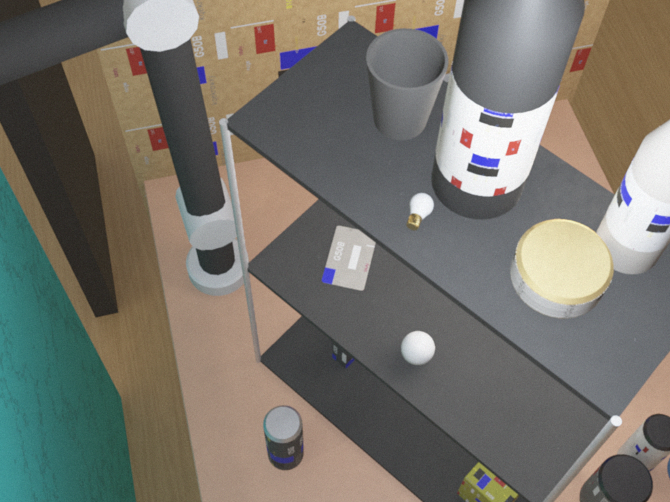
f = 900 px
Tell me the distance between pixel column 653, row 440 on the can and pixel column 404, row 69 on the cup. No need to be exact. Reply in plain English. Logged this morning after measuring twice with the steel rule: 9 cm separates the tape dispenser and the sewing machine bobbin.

Around 65 cm, point to point.

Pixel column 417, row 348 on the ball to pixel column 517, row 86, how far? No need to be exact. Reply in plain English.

Roughly 44 cm in a straight line.

